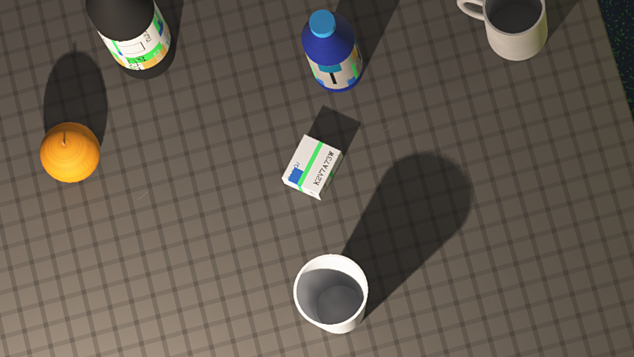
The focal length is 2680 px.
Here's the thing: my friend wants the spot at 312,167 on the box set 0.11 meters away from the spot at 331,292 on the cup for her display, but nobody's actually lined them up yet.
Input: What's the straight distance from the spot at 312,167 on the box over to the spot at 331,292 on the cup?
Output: approximately 0.15 meters
